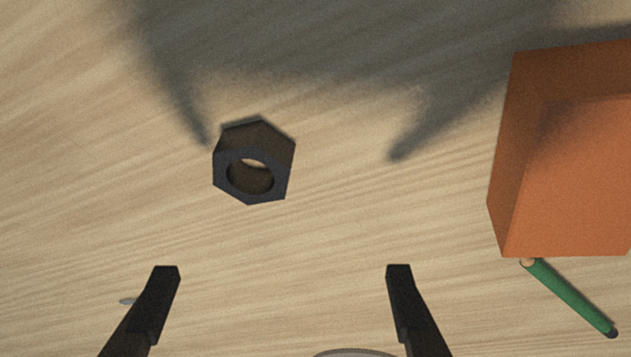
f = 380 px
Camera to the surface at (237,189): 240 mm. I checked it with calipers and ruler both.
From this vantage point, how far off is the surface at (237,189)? The distance from the camera to the surface at (237,189) is 240 mm.
